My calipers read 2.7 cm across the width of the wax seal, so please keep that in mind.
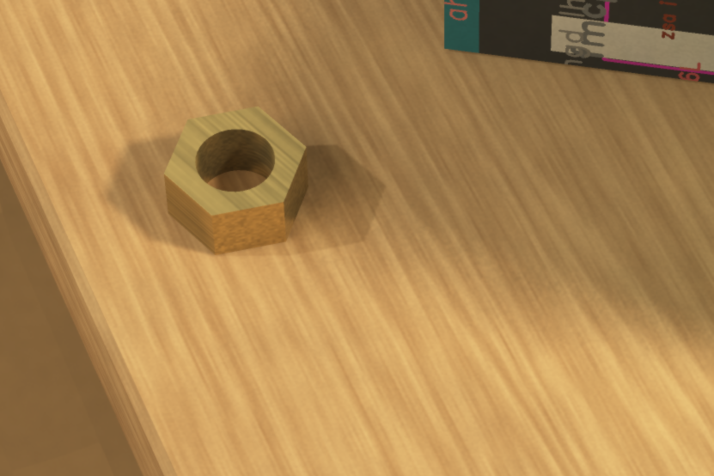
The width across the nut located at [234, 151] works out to 2.9 cm.
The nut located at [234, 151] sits 73 cm from the camera.
